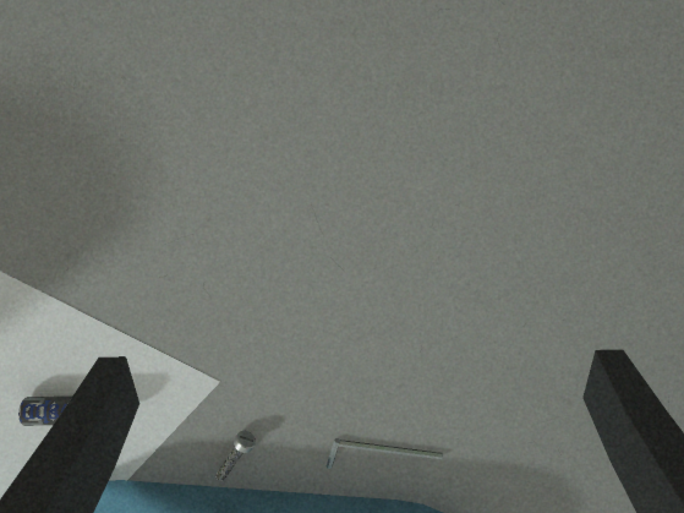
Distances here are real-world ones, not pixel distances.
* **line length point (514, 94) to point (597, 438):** 21.2 cm.
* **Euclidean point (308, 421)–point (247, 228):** 12.4 cm.
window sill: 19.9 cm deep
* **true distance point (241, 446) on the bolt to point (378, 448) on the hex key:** 7.5 cm.
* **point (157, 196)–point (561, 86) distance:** 16.4 cm.
